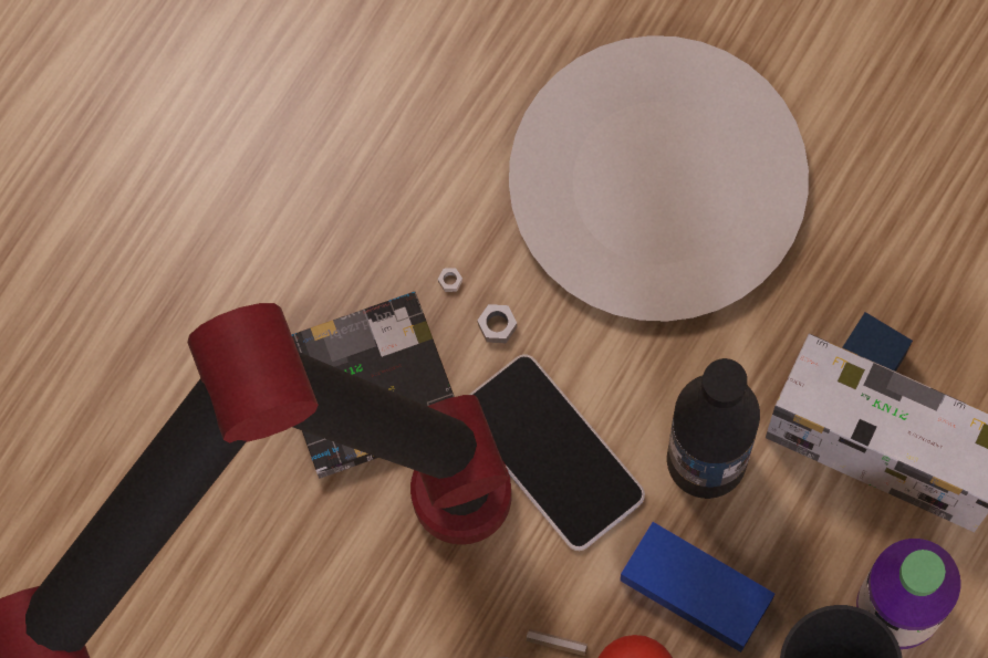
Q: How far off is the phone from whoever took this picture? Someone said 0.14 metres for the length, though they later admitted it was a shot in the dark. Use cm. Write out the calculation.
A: Actual size ≈ 14.5 cm
Endpoints: (490, 378), (613, 526)
Size in pixels = sqrt((613 - 490)^2 + (526 - 378)^2) = 192 px
Focal length ≈ 2800 px
Distance = focal length * actual size / size in pixels = 2800 * 14.5 / 192 = 211.5 cm
